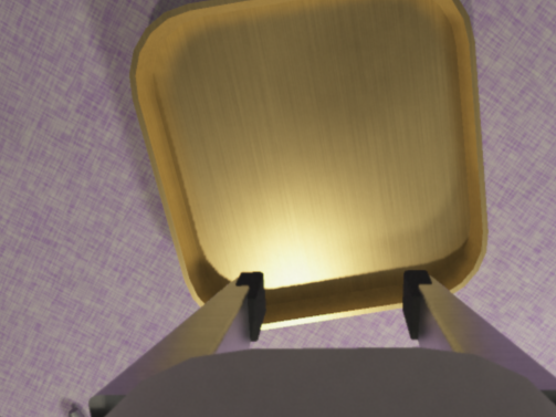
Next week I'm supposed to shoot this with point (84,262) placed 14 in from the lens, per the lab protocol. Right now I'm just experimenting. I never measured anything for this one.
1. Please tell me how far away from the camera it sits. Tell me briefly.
Around 13.7 in.
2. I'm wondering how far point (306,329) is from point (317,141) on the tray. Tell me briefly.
Roughly 5.4 in in a straight line.
